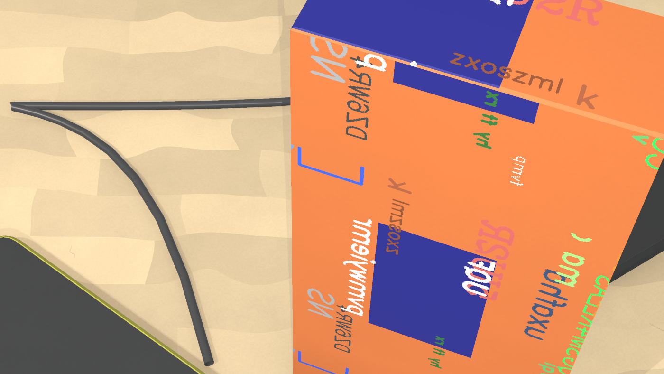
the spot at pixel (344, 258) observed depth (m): 0.31
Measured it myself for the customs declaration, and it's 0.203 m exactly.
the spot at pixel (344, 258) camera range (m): 0.203
